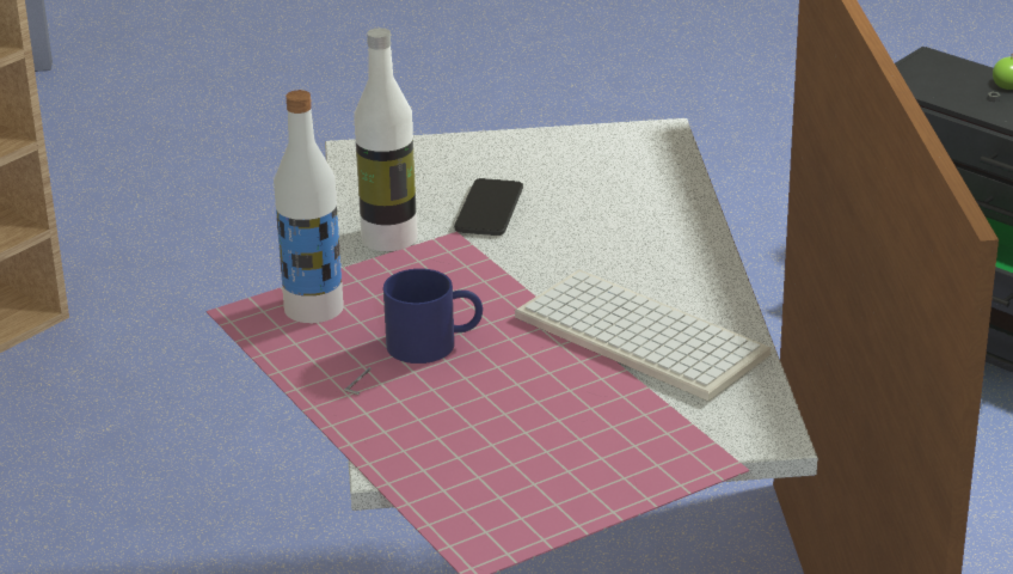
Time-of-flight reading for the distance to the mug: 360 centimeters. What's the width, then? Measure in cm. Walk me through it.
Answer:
Distance from the camera = 360.0 cm (given)
Edge pixels: (385, 315), (482, 315)
Apparent size = 482 - 385 = 97 px
Focal length ≈ 2220 px
Physical size = distance from the camera × apparent size / focal length = 360.0 × 97 / 2220 = 15.7 cm
